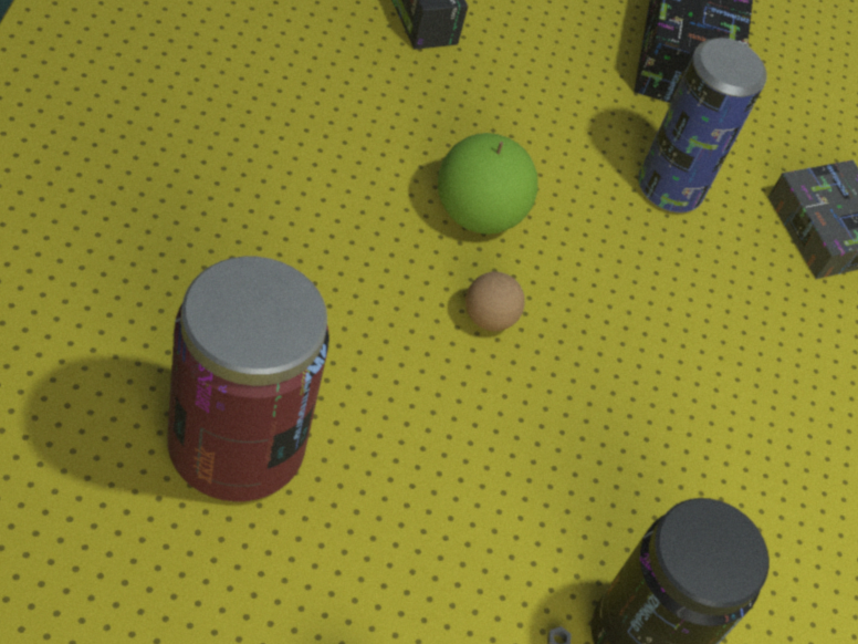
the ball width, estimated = 1.5 in
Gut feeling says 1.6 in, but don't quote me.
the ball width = 1.5 in
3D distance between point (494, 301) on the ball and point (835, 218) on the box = 11.3 in
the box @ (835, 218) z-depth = 41.9 in
